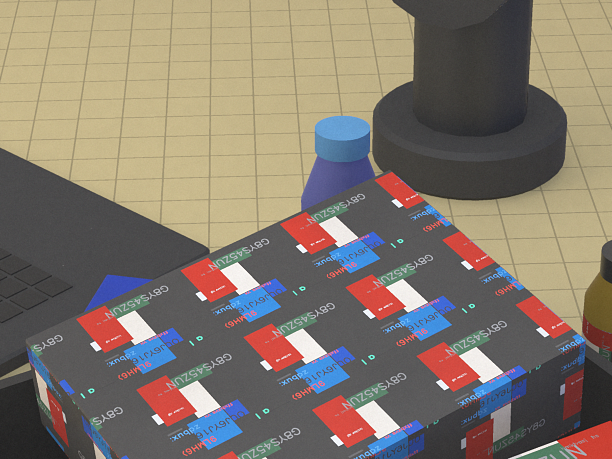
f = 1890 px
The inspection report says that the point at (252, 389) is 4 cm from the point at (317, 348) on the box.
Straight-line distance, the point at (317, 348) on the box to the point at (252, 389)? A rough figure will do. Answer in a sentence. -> It comes to 4 cm.
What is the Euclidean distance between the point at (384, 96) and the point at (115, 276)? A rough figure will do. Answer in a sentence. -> I get 31 cm.
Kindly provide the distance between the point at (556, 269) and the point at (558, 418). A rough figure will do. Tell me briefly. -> 28 cm
